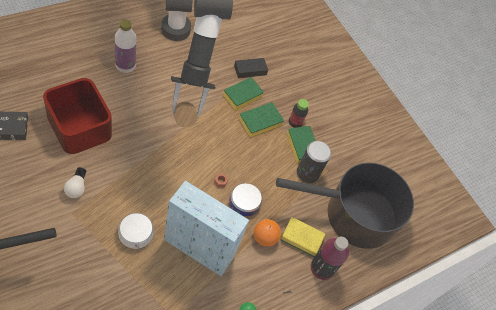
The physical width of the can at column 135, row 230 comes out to 8 cm.
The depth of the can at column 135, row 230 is 146 cm.
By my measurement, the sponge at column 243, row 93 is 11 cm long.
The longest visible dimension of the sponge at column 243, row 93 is 11 cm.
